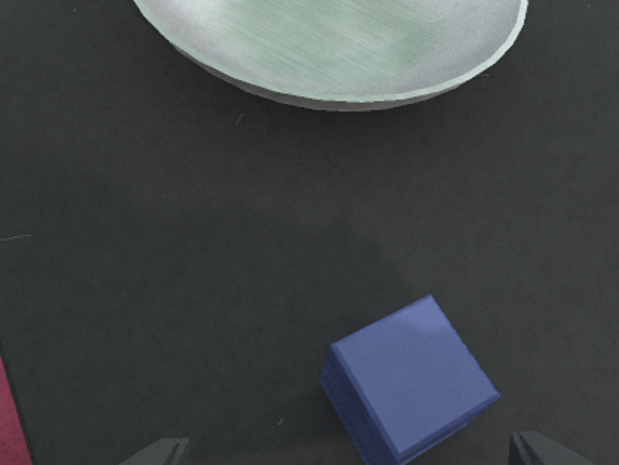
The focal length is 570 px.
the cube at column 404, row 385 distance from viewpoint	16 centimetres
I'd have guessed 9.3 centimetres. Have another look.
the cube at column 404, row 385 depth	16 centimetres
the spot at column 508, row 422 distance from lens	19.2 centimetres
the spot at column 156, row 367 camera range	19.4 centimetres
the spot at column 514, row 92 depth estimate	27.8 centimetres
